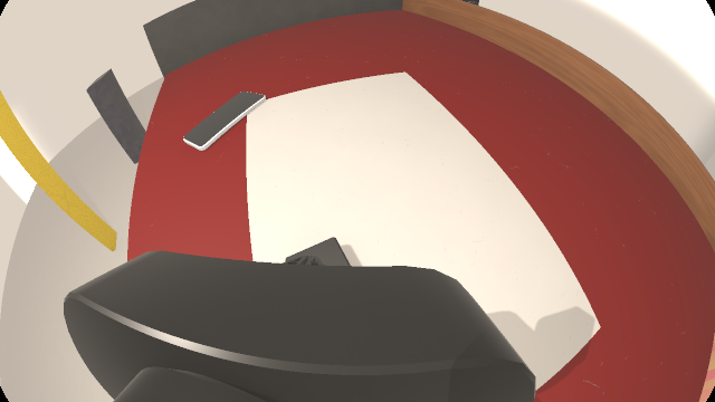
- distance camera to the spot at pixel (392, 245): 22.1 cm.
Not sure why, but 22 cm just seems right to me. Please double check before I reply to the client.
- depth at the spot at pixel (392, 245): 22.1 cm.
